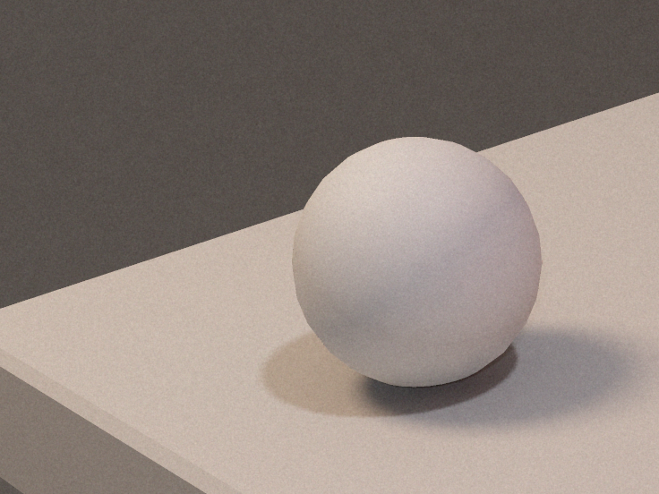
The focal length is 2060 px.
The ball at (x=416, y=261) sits 30.9 cm from the camera.
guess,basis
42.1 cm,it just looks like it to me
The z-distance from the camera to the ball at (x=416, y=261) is 30.9 cm.
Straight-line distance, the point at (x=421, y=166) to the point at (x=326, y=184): 1.6 cm.
